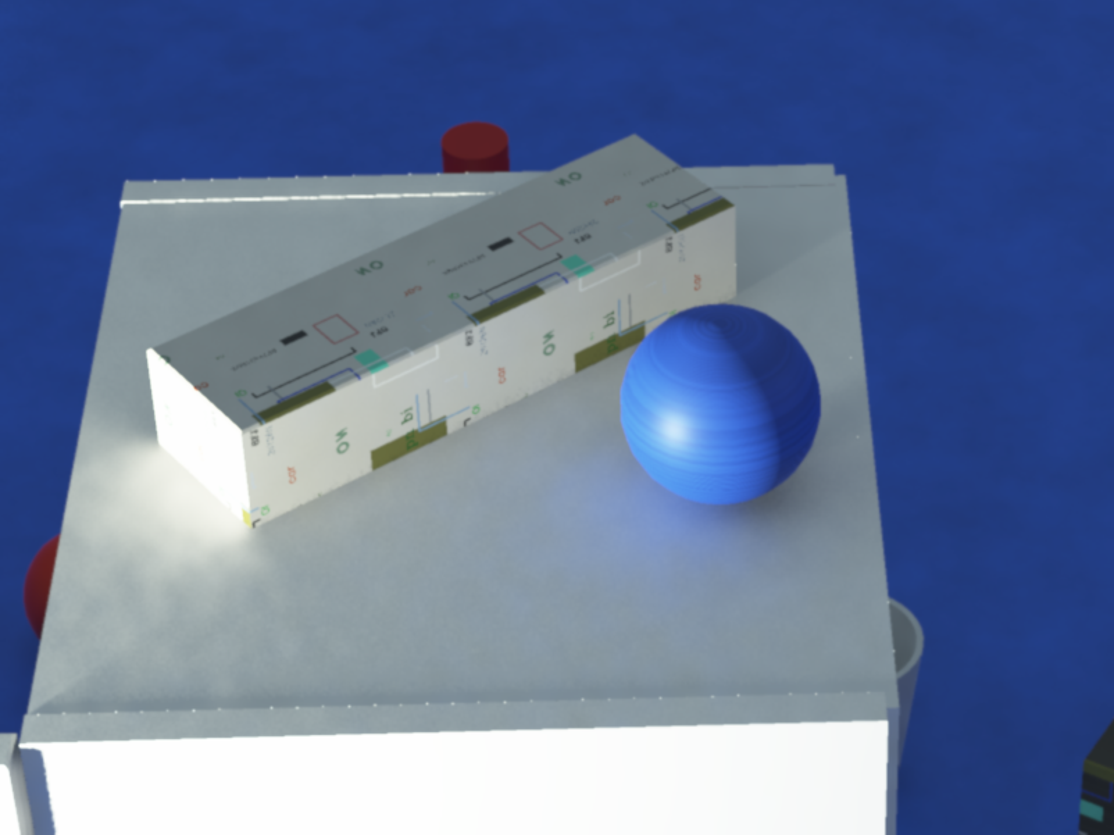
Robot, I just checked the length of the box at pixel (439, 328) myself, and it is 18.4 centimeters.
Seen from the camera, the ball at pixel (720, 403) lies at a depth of 97 centimeters.
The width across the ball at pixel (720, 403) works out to 5.6 centimeters.
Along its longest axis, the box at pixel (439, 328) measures 18.4 centimeters.
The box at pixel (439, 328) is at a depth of 101.6 centimeters.
